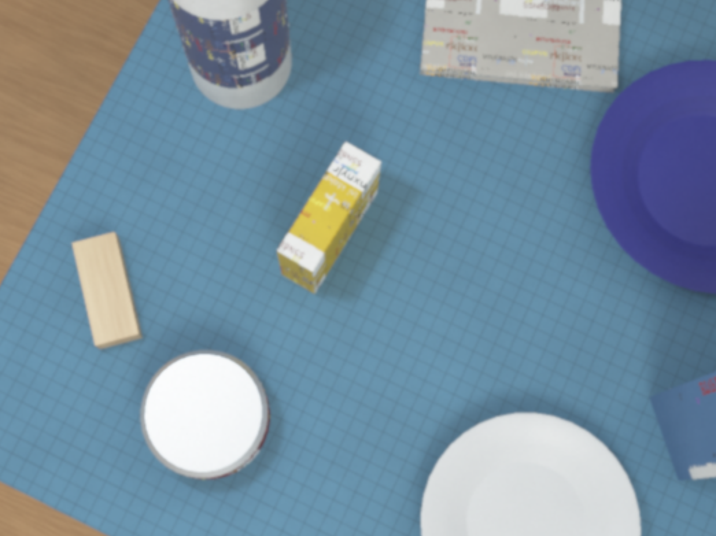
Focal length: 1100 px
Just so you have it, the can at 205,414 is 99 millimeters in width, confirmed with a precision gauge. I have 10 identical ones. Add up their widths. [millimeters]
990 millimeters
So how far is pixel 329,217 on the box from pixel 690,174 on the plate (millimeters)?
323 millimeters
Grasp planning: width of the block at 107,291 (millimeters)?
38 millimeters
